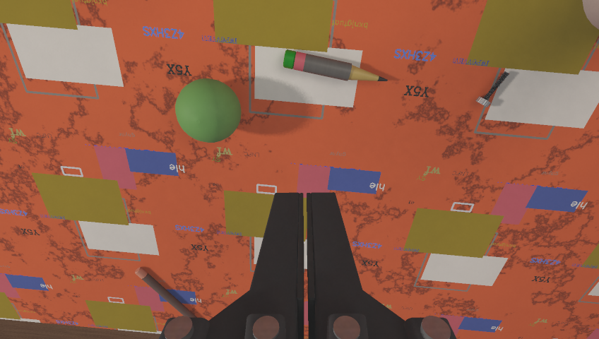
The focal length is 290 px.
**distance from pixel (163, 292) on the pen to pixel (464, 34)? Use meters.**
Straight line: 0.477 metres.

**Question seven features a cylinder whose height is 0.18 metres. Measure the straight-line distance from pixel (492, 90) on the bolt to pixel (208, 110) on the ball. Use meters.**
roughly 0.252 metres

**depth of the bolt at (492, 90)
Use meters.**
Close to 0.262 metres.

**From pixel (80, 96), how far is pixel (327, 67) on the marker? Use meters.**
Estimated: 0.247 metres.

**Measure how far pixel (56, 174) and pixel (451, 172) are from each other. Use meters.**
That's roughly 0.447 metres.

